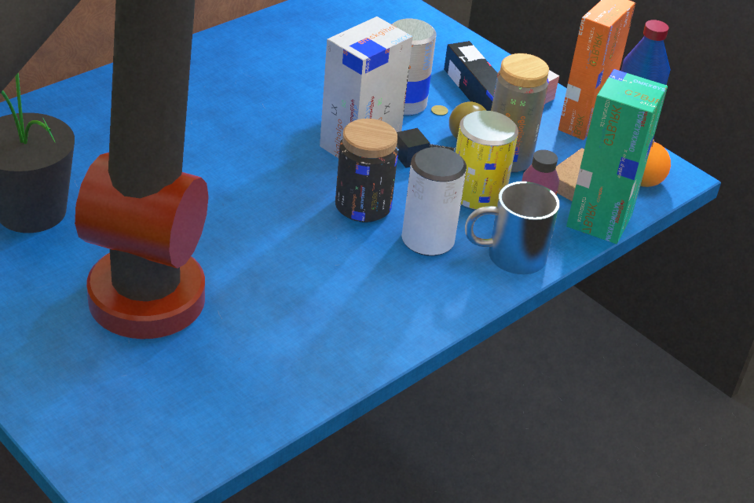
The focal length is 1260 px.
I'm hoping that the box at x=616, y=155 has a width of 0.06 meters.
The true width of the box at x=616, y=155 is 0.08 meters.
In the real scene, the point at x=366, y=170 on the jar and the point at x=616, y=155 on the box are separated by 0.3 meters, point to point.
